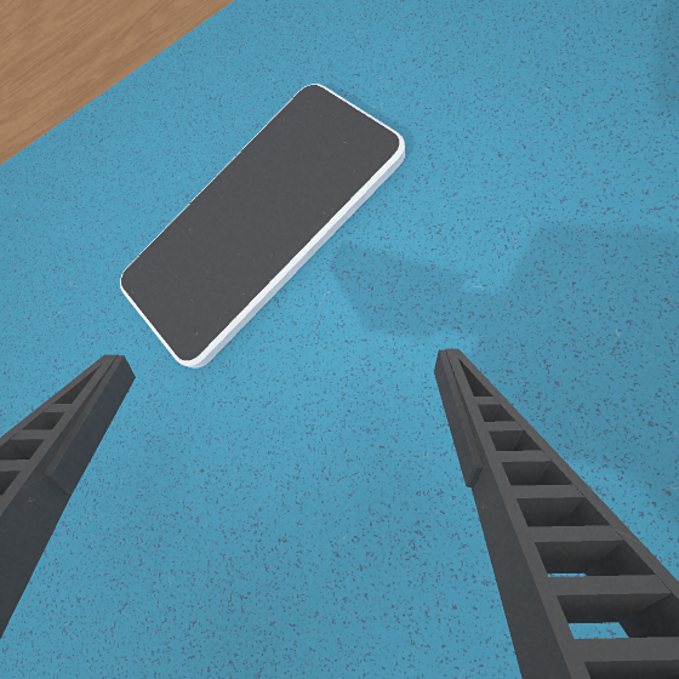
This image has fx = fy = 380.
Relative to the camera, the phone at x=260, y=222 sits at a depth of 17.4 cm.
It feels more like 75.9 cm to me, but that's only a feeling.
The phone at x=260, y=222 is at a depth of 17.4 cm.
